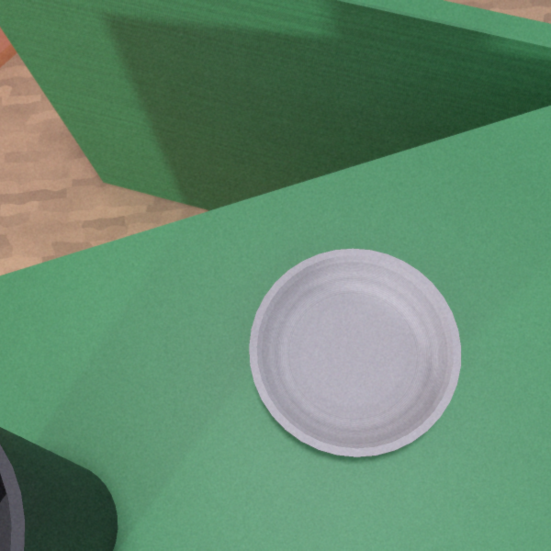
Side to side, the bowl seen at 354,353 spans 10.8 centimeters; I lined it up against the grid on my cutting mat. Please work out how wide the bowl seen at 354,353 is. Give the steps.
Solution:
Real size = 10.8 cm (your figure)
So the width is 10.8 cm.
